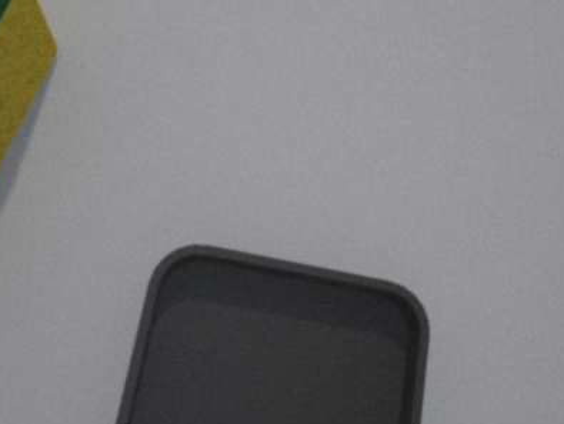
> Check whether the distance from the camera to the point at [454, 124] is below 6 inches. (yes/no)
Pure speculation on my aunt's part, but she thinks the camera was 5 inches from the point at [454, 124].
No
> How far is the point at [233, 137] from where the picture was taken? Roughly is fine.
7 inches
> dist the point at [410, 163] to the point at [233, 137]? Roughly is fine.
2 inches
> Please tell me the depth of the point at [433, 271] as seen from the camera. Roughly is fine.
7 inches
